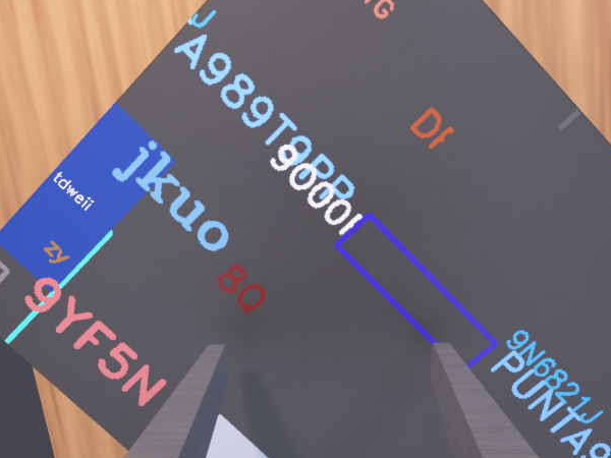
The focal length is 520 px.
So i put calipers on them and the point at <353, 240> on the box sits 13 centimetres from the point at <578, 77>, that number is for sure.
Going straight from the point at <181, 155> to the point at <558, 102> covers 15.7 centimetres.
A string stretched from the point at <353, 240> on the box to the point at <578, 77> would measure 13 centimetres.
